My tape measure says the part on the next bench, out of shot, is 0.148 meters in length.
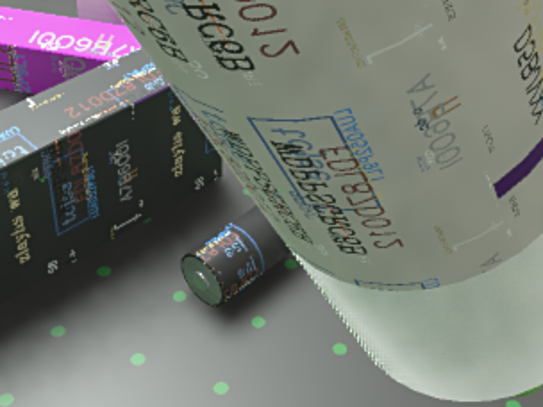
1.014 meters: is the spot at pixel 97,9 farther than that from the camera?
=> no
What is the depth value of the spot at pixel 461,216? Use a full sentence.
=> The spot at pixel 461,216 has a depth from the camera of 0.215 meters.
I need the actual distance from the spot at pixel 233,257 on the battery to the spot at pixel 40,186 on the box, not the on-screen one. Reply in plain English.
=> Straight-line distance, the spot at pixel 233,257 on the battery to the spot at pixel 40,186 on the box: 0.105 meters.
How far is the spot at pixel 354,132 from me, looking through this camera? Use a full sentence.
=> The distance from the camera to the spot at pixel 354,132 is 0.186 meters.
